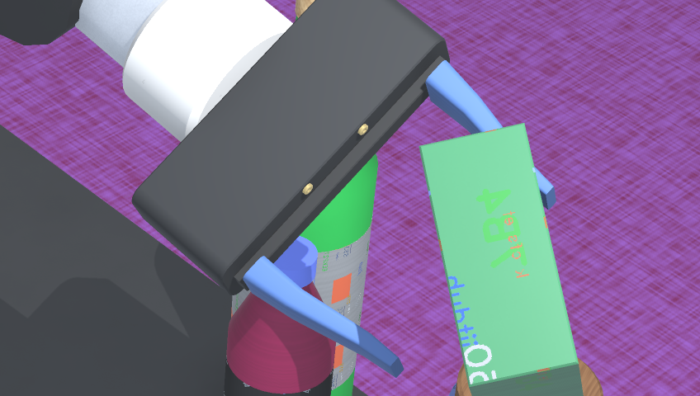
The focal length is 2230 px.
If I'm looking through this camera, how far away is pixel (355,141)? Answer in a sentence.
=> Relative to the camera, pixel (355,141) sits at a depth of 92.8 cm.
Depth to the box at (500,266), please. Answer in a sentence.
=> The distance from the camera to the box at (500,266) is 82 cm.
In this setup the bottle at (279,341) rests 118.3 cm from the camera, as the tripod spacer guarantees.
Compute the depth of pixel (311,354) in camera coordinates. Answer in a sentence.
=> The distance between the lens and pixel (311,354) is 119 cm.
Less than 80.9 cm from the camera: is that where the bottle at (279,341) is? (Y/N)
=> N.
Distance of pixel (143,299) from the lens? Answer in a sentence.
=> The camera is separated from pixel (143,299) by 141.6 cm.
